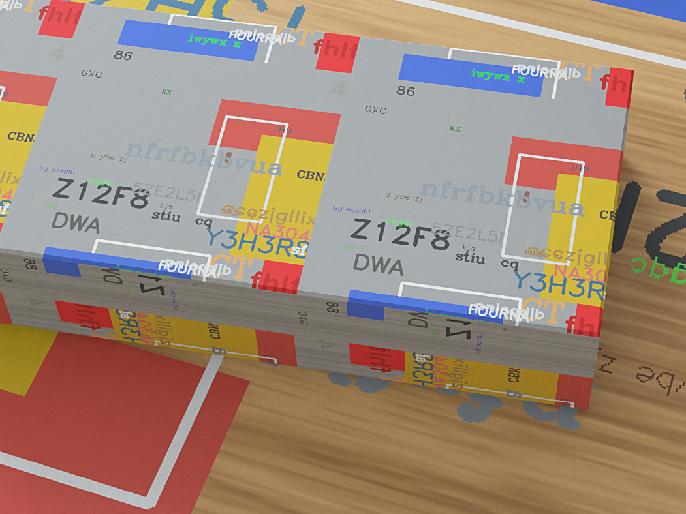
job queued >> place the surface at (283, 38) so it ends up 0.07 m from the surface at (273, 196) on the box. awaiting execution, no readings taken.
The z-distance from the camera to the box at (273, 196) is 0.441 m.
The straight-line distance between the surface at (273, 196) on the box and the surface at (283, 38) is 0.053 m.
